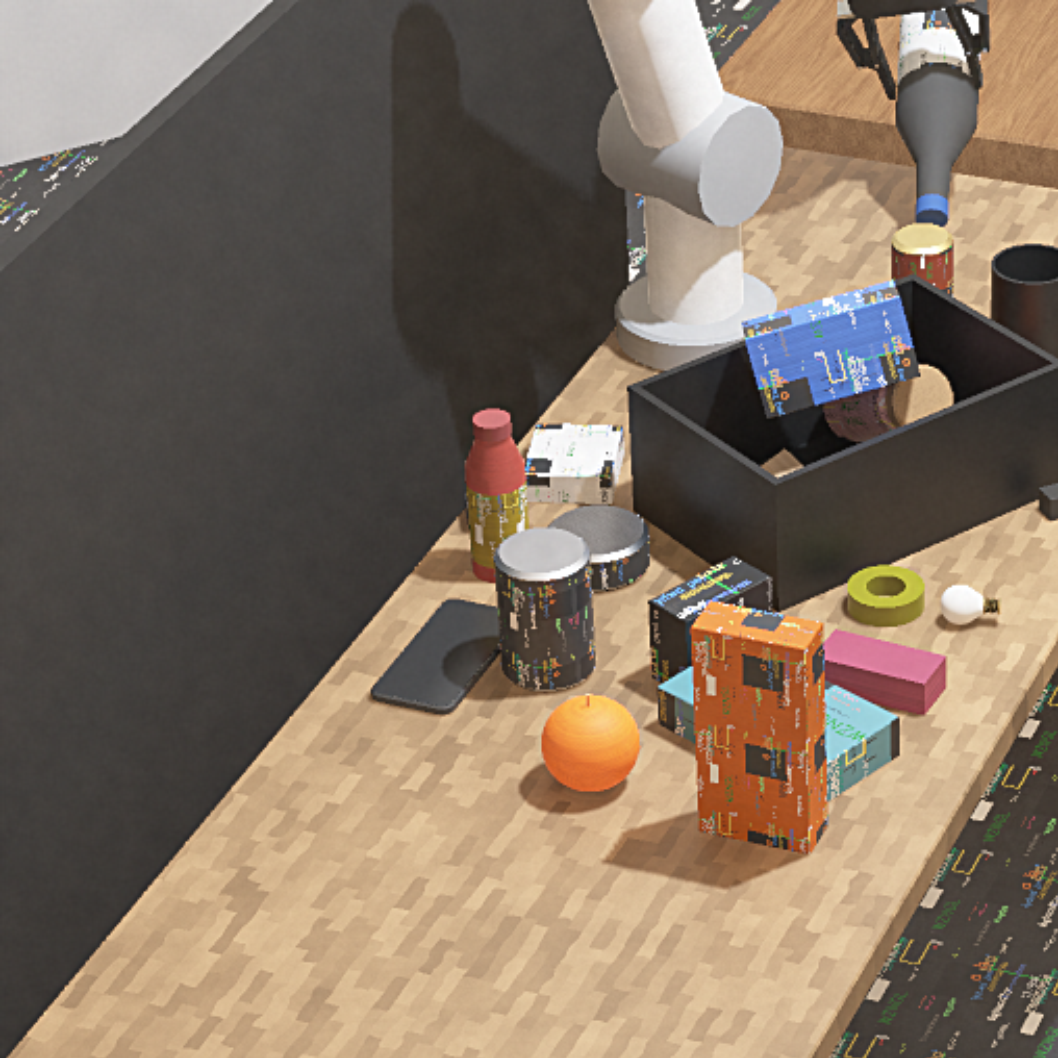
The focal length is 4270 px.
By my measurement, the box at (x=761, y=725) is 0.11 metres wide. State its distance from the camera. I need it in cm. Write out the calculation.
True span = 11.0 cm (as stated)
Edge pixels: (695, 729), (824, 726)
Apparent span = sqrt((824 - 695)^2 + (729 - 726)^2) = 129 px
Distance from the camera = focal length * true span / apparent span = 4270 * 11.0 / 129 = 364.1 cm
